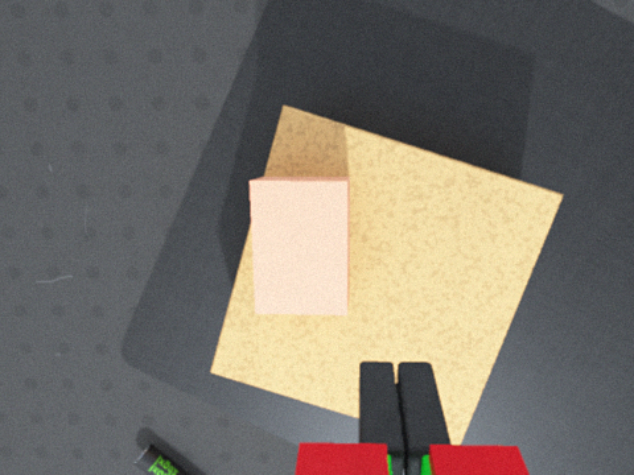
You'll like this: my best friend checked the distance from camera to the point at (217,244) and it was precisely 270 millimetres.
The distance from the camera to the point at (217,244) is 270 millimetres.
